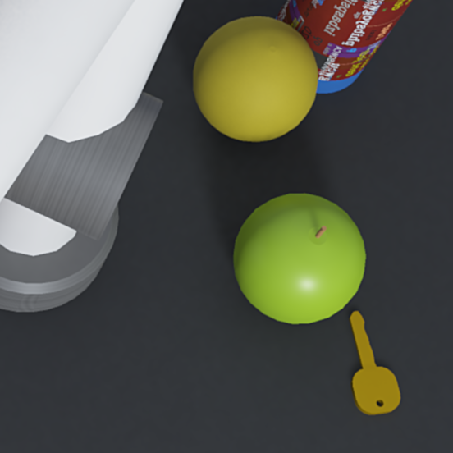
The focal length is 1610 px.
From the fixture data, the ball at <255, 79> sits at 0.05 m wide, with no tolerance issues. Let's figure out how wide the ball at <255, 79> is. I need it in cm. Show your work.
Actual size = 5.0 cm (your figure)
Answer: 5.0 cm
